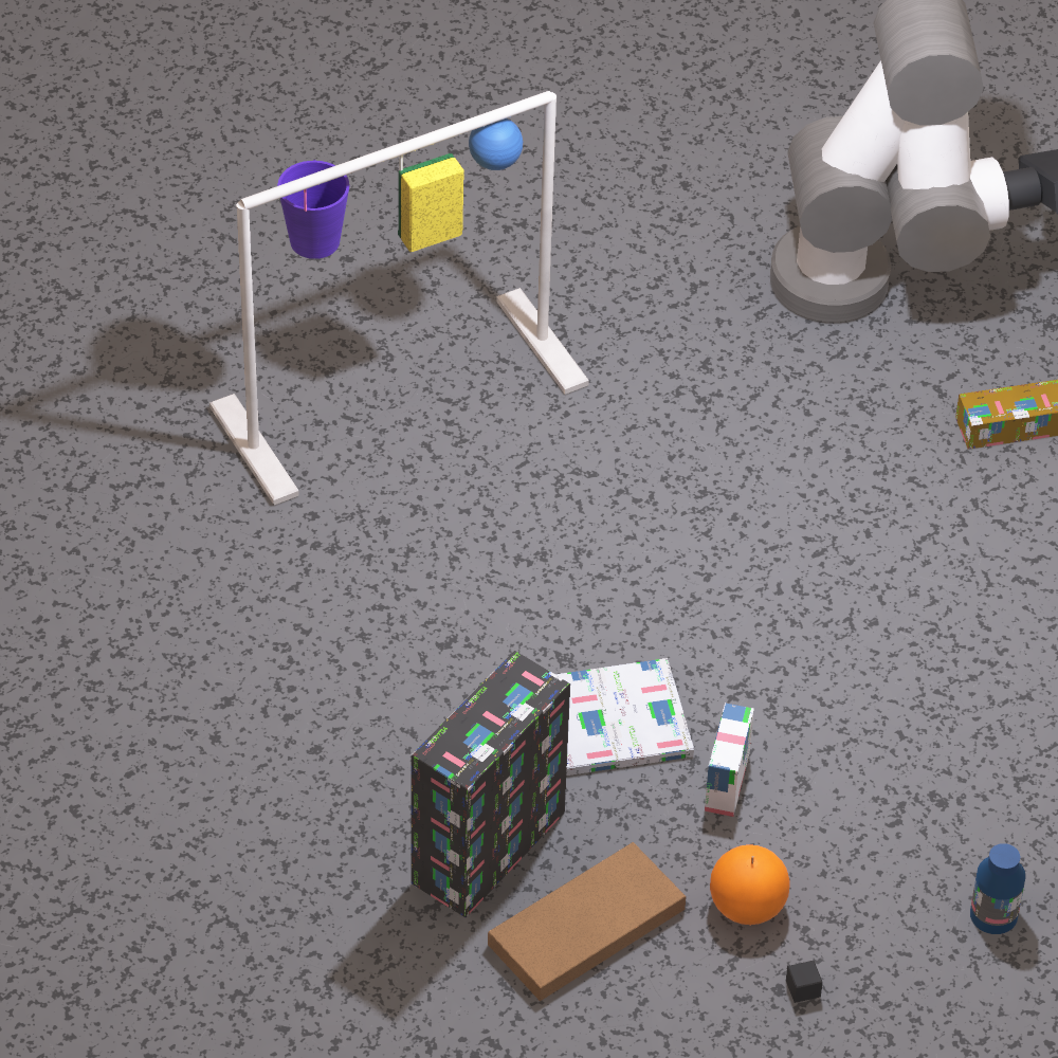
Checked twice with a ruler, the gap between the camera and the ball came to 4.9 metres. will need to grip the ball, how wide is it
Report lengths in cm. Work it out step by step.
Depth = 490.0 cm (as stated)
Endpoints: (472, 155), (522, 137)
Span in the image = √((522 - 472)² + (155 - 137)²) = 53 px
Focal length ≈ 4000 px
True span = depth × span in the image / focal length = 490.0 × 53 / 4000 = 6.5 cm
